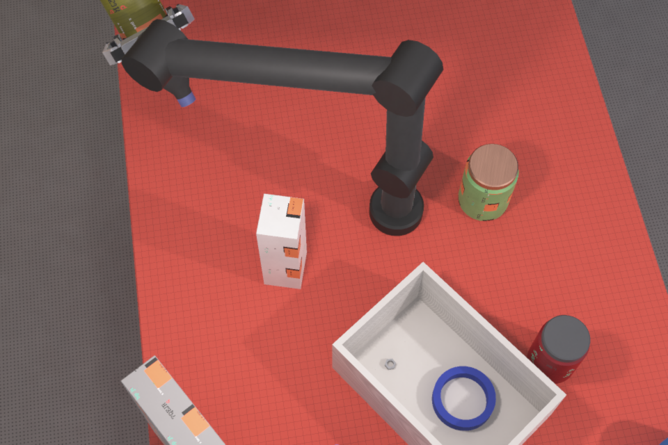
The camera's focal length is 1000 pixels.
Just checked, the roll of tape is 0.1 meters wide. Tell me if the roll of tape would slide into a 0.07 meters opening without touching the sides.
No
